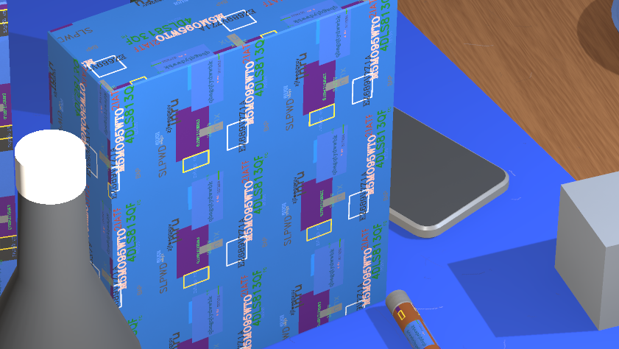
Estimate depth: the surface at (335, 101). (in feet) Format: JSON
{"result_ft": 6}
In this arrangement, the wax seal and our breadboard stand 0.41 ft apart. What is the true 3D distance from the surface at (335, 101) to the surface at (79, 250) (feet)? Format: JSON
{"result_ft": 1}
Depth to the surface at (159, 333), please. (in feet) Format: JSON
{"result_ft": 6}
